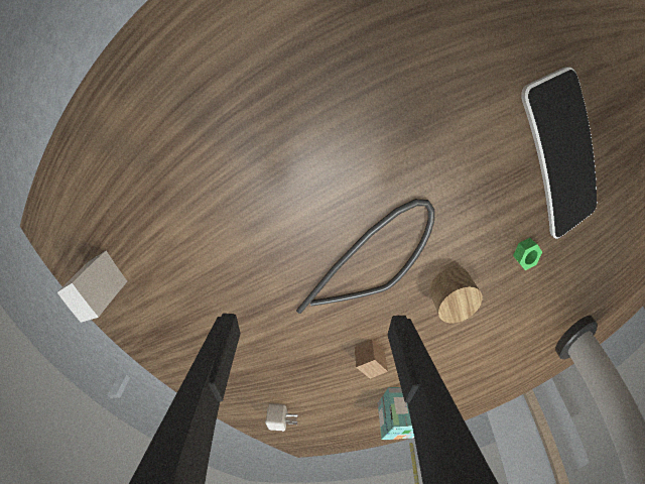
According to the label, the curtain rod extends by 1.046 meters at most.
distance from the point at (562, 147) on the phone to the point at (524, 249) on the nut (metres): 0.101
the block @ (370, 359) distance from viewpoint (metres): 0.254
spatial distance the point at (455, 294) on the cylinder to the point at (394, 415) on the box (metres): 0.201
